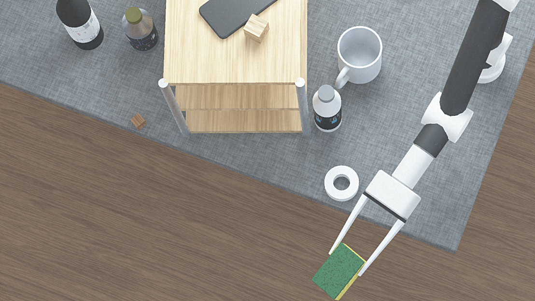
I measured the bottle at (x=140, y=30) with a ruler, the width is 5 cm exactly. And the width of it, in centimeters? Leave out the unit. 5
